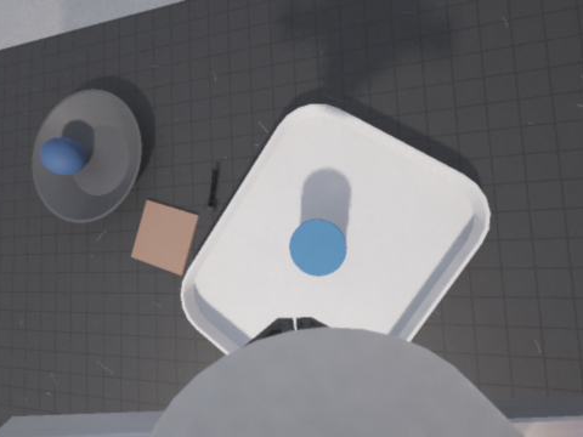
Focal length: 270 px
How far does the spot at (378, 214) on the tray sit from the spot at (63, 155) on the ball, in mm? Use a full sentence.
The vector from the spot at (63, 155) on the ball to the spot at (378, 214) on the tray has a length of 317mm.
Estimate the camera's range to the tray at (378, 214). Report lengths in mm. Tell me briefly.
The camera is separated from the tray at (378, 214) by 243mm.
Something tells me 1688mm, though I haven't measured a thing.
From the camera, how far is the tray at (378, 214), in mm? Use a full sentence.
In camera coordinates, the tray at (378, 214) has a depth of 243mm.
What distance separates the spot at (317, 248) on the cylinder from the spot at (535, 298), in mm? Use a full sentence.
The 3D distance between the spot at (317, 248) on the cylinder and the spot at (535, 298) comes to 175mm.
